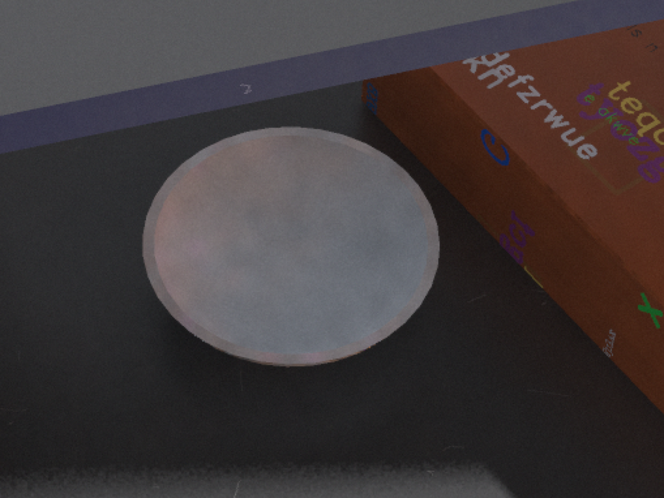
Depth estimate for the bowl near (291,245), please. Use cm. 57.8
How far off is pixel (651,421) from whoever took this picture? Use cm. 55.2
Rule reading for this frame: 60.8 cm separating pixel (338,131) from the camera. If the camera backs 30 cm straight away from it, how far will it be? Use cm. 90.8
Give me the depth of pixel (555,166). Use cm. 55.2
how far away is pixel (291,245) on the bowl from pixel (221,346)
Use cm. 5
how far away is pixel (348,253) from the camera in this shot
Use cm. 57.7
